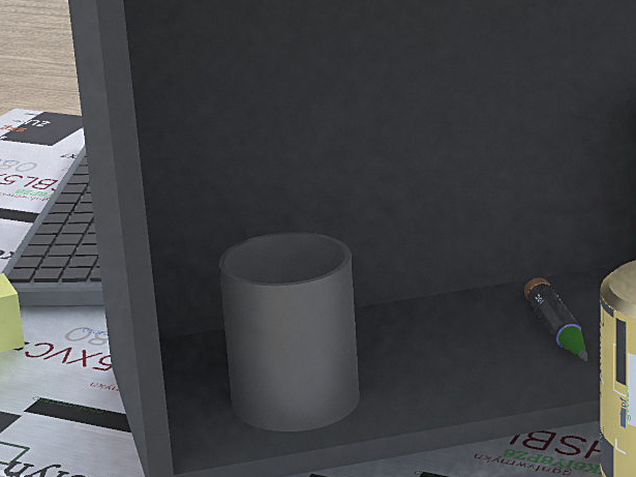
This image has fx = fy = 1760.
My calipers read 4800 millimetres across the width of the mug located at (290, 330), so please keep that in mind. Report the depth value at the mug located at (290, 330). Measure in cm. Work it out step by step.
4800 millimetres can't be right, so I'll go by the picture.
True span: about 7.0 cm
Endpoints: (225, 335), (354, 327)
Span in pixels = sqrt((354 - 225)^2 + (335 - 327)^2) = 129 px
Distance from the camera = focal length * true span / span in pixels = 1760 * 7.0 / 129 = 95.5 cm
